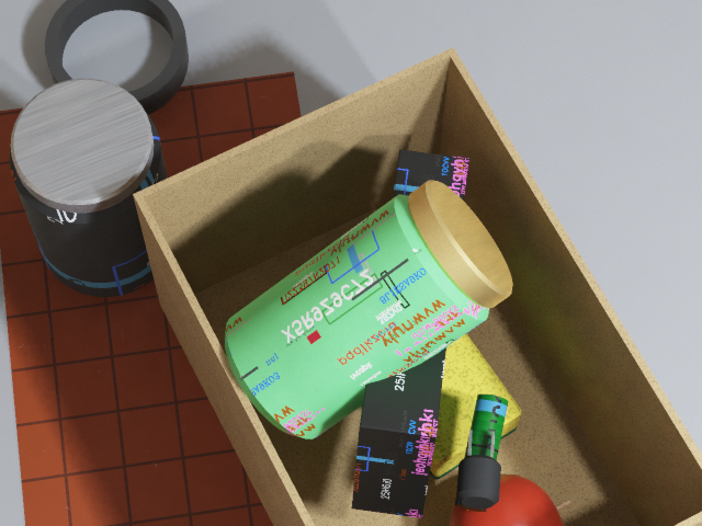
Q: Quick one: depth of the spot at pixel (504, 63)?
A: about 125 cm
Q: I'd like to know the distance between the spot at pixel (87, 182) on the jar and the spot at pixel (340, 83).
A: about 24 cm
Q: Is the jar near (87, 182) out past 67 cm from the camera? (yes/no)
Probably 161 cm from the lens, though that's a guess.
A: yes
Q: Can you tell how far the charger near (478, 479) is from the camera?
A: about 103 cm
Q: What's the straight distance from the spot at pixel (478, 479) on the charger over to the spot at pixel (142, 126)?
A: about 28 cm
